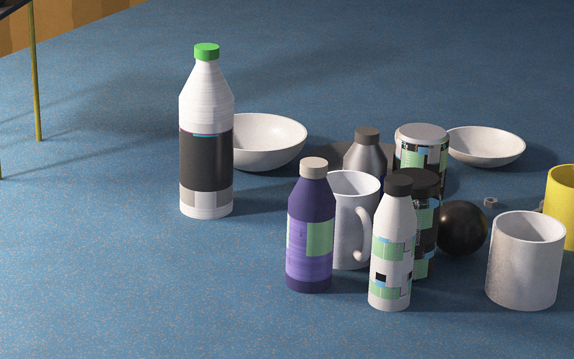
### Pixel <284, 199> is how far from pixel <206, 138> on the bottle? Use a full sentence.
Taking depth into account, pixel <206, 138> on the bottle and pixel <284, 199> are 0.16 metres apart.

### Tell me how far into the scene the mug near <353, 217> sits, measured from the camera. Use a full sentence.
The camera sees the mug near <353, 217> at a depth of 1.206 metres.

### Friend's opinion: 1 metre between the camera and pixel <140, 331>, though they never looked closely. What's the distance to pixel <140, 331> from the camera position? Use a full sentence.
Relative to the camera, pixel <140, 331> sits at a depth of 1.1 metres.

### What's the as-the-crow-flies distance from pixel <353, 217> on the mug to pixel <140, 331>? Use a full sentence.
The distance from pixel <353, 217> on the mug to pixel <140, 331> is 0.273 metres.

